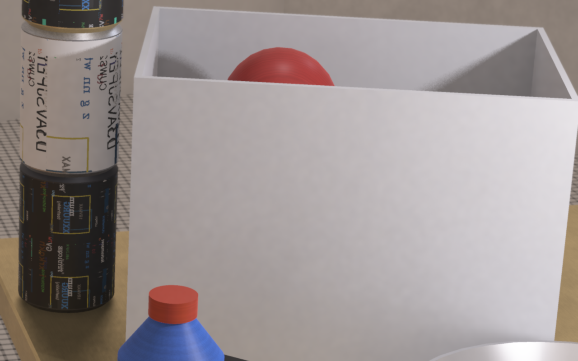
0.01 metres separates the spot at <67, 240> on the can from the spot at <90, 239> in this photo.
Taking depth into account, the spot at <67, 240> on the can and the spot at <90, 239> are 0.01 metres apart.
